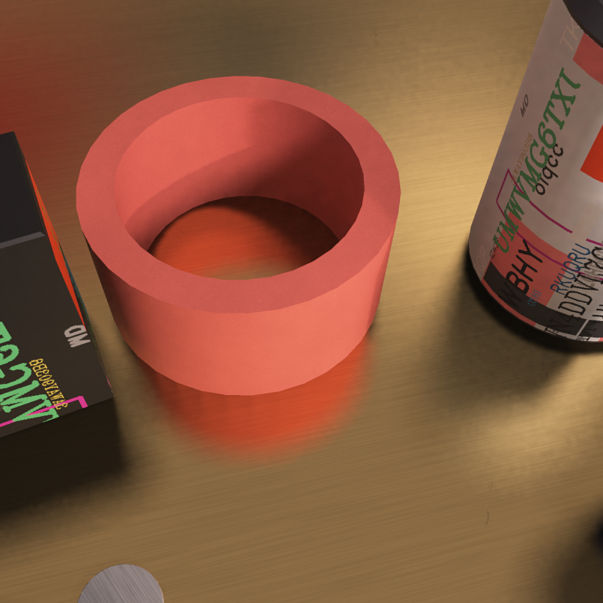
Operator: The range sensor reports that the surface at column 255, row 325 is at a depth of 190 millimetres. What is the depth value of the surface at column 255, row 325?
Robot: 190 millimetres, as you mentioned.
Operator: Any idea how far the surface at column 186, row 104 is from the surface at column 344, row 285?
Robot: I get 88 millimetres.
